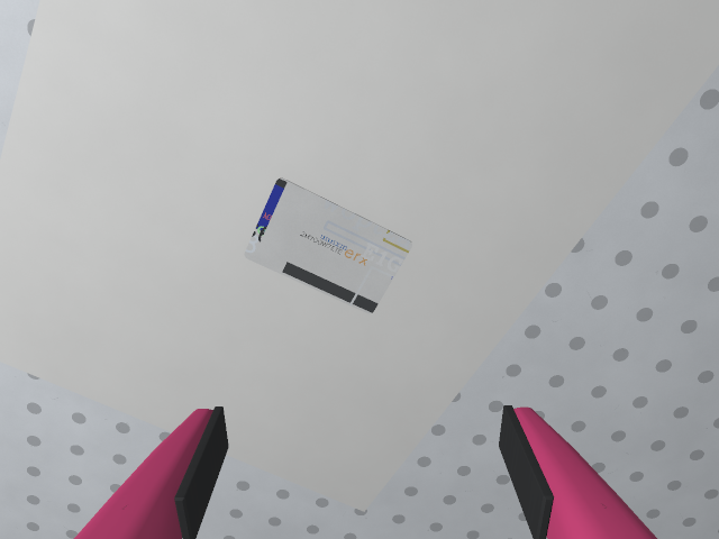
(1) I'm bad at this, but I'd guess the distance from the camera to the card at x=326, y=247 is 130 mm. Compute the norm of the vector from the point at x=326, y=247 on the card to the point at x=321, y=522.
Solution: 230 mm
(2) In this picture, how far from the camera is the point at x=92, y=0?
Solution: It's 232 mm away.
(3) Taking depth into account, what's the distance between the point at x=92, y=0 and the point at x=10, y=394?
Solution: approx 261 mm
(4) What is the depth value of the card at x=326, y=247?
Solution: Roughly 281 mm.
